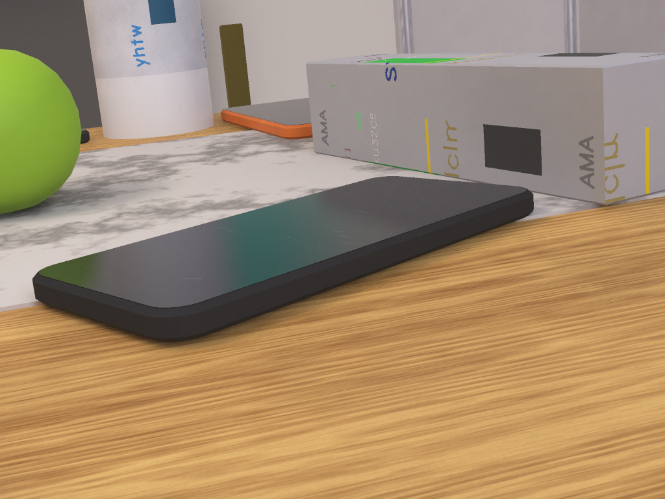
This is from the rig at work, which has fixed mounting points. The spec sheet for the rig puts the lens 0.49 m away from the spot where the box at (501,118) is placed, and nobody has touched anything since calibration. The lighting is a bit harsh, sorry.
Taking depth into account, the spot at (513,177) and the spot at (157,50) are 0.464 m apart.
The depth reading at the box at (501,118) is 0.49 m.
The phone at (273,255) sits 0.358 m from the camera.
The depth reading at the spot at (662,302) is 0.307 m.
